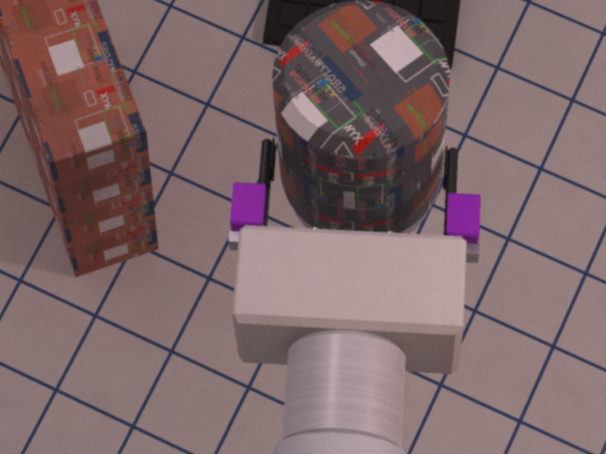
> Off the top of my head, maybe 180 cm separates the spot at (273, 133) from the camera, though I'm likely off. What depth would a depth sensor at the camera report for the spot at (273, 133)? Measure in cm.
137.4 cm
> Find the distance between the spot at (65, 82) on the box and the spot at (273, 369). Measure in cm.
26.3 cm
